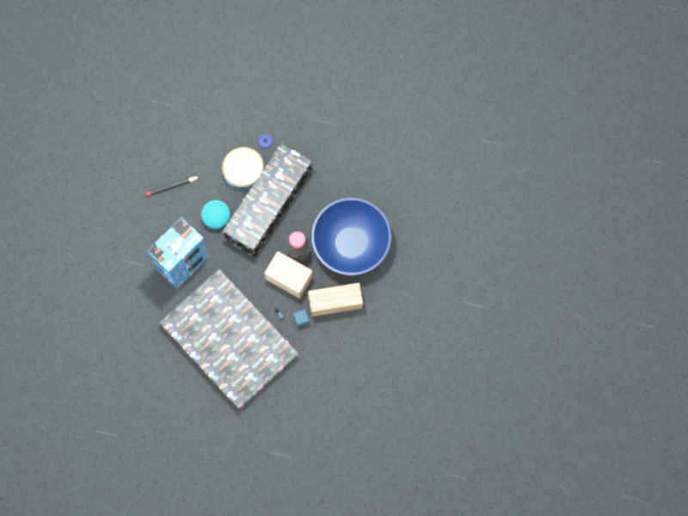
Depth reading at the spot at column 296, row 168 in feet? 9.2 ft
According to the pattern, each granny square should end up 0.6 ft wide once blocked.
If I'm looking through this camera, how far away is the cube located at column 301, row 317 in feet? 9.1 ft
